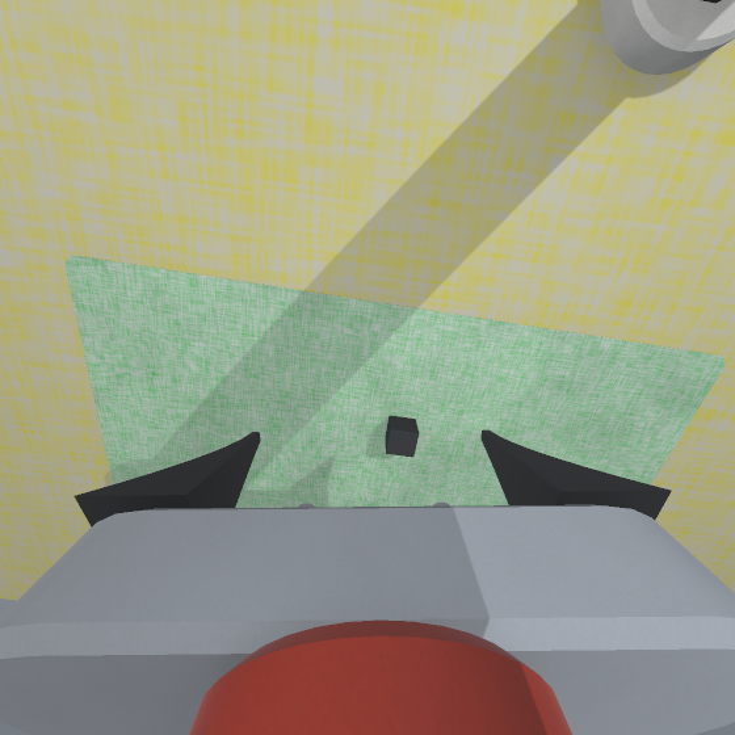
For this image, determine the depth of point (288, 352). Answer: 0.23 m.
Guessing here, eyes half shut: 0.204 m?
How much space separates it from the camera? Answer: 0.23 m.
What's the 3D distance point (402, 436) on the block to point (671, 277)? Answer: 0.236 m.
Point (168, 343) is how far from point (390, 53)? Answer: 0.26 m.
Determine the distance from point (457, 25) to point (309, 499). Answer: 0.381 m.
